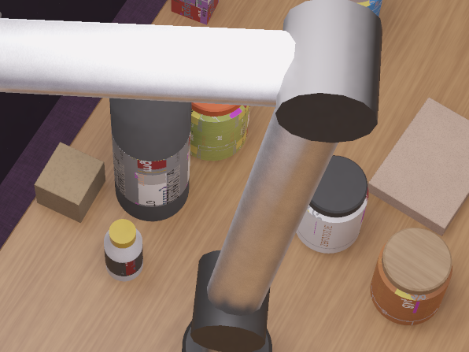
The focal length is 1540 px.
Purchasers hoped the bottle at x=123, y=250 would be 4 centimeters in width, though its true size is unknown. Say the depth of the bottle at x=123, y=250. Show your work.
Real span ≈ 4.3 cm
Endpoints: (104, 250), (142, 250)
Apparent span = 142 - 104 = 38 px
Depth = focal length * real span / apparent span = 1540 * 4.3 / 38 = 174.3 cm
